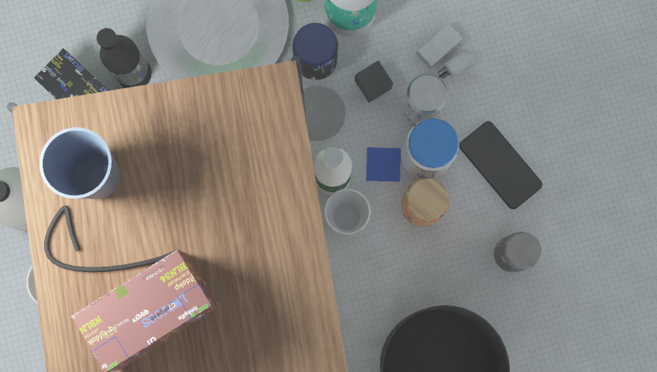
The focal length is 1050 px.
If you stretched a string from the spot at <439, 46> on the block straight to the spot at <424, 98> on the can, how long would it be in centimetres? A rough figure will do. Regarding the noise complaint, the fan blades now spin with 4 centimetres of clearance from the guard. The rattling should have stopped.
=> Roughly 15 centimetres
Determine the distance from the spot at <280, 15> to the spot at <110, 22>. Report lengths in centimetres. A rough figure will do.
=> Roughly 30 centimetres
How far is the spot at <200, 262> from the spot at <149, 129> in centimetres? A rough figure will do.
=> Roughly 16 centimetres
